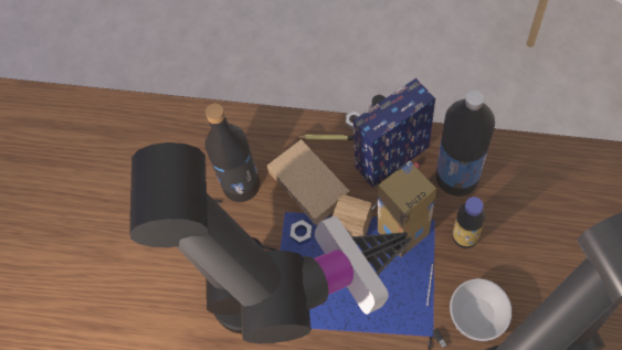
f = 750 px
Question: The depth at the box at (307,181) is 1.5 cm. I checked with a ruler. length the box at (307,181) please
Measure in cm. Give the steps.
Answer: 1.5 cm can't be right, so I'll go by the picture.
Distance ≈ 148.1 cm
Endpoints: (283, 152), (334, 210)
Apparent span = √((334 - 283)² + (210 - 152)²) = 77 px
Actual span = distance × apparent span / focal length = 148.1 × 77 / 750 = 15.2 cm
